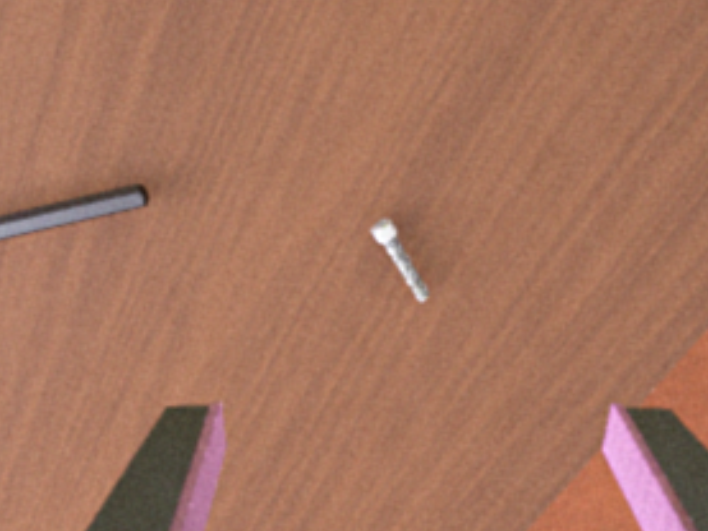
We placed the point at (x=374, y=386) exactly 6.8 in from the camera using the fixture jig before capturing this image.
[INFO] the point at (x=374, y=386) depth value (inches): 6.8
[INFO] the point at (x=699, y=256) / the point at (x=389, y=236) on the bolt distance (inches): 3
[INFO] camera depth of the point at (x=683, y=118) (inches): 5.5
